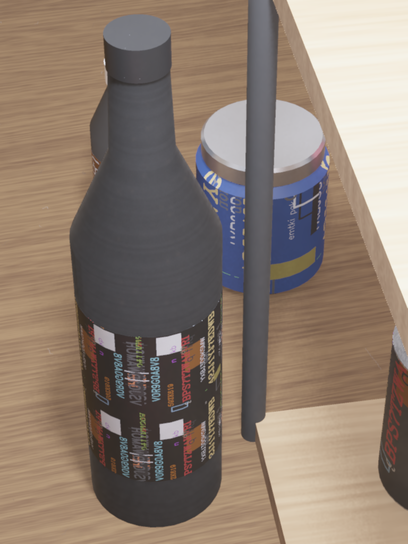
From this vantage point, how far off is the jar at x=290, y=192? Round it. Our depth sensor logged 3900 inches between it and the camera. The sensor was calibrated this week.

I think there's been a mix-up: it looks like 34 inches, not 3900 inches.

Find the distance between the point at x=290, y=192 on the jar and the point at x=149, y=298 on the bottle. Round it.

Around 9 inches.

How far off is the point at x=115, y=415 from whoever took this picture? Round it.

Around 29 inches.

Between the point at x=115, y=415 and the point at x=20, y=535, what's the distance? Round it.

Around 4 inches.

